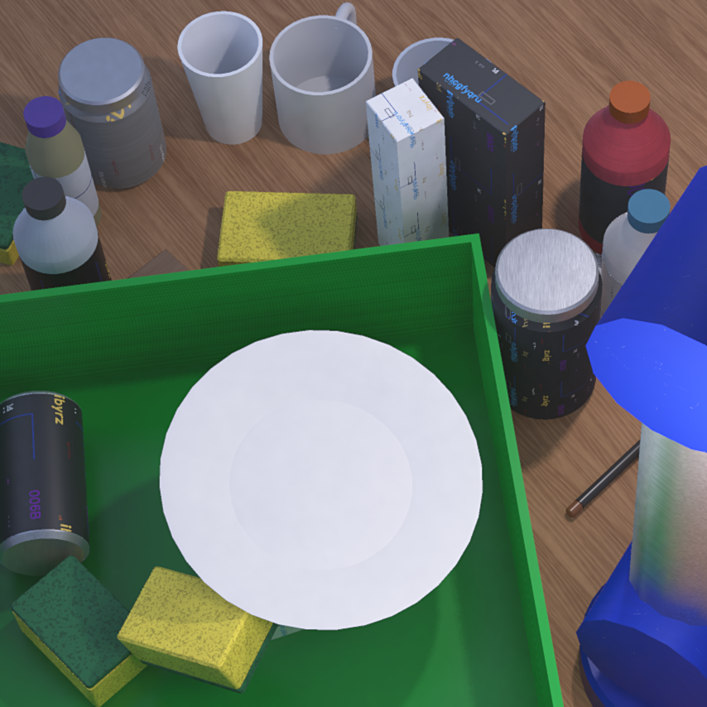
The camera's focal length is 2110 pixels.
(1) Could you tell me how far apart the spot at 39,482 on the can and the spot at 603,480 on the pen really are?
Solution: They're about 1.3 feet apart.
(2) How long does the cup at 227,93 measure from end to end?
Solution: Estimated 0.4 feet.
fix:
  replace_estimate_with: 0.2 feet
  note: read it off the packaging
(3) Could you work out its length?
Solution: 0.2 feet end to end.
